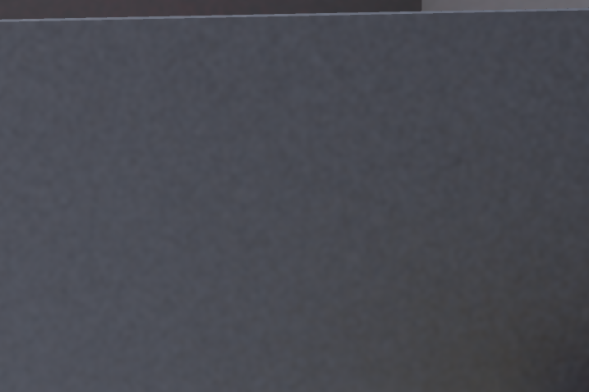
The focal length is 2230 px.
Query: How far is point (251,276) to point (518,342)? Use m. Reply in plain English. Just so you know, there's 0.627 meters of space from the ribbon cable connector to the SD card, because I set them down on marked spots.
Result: ~0.097 m
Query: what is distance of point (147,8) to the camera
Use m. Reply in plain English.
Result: Approximately 0.954 m.
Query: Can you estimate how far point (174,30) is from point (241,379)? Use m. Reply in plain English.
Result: 0.118 m
